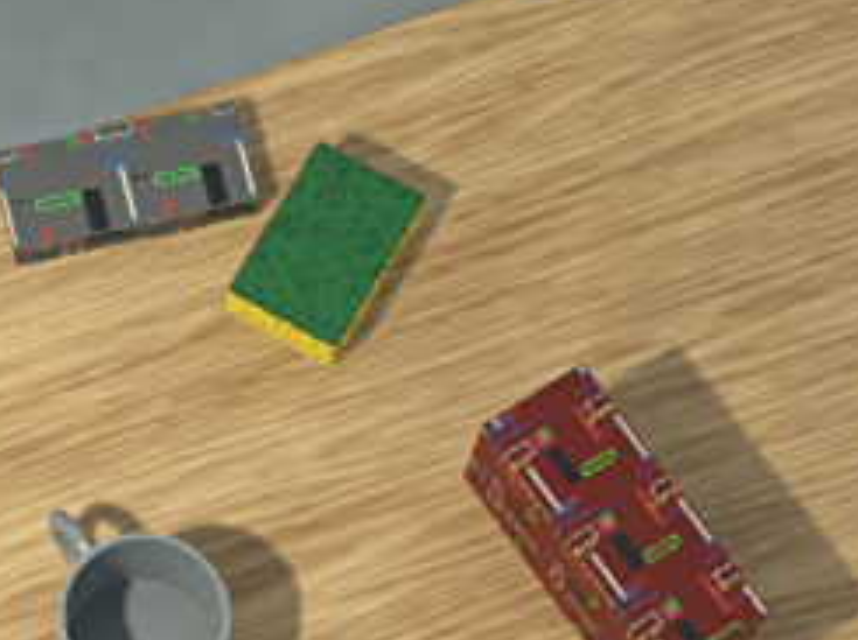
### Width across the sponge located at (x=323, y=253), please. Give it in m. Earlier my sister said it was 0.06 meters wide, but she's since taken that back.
0.07

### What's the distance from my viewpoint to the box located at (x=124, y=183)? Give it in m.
1.78

